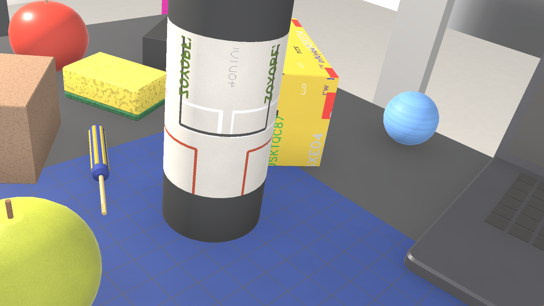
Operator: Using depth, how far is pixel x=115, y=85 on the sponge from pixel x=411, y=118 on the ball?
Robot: About 294 mm.
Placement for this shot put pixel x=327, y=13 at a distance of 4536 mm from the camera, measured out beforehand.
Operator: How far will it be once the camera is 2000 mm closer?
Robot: 2536 mm.
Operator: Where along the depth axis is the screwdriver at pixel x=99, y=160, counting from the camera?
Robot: About 396 mm.
